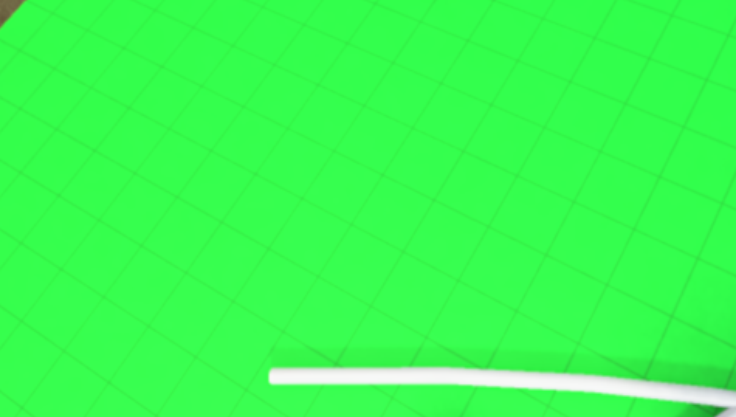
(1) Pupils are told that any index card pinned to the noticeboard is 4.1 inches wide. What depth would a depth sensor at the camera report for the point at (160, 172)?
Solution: It's roughly 10.4 inches from the lens.
